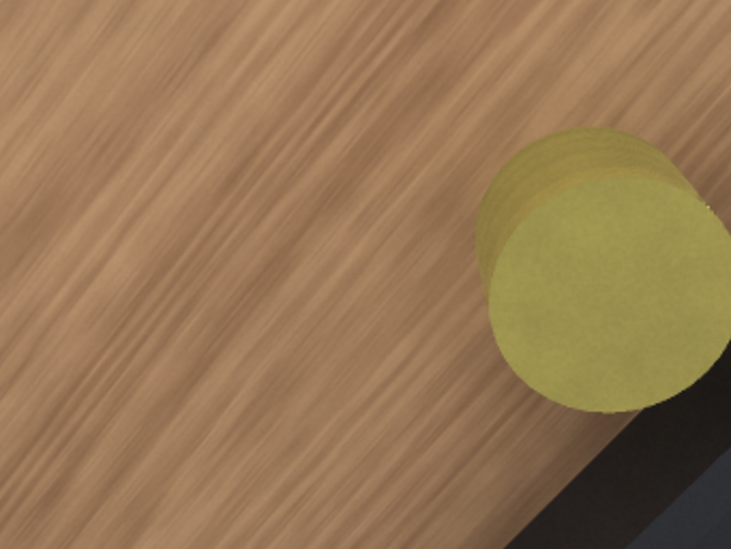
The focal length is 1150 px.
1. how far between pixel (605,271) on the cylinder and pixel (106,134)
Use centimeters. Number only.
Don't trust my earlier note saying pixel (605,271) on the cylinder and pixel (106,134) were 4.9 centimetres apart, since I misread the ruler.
7.8
